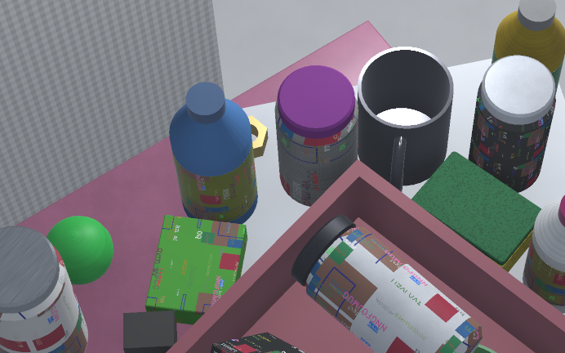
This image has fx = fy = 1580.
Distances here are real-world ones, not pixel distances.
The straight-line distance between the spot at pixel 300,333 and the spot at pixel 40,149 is 0.72 meters.
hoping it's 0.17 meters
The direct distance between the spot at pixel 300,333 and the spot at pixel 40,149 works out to 0.72 meters.
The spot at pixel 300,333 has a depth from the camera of 1.29 meters.
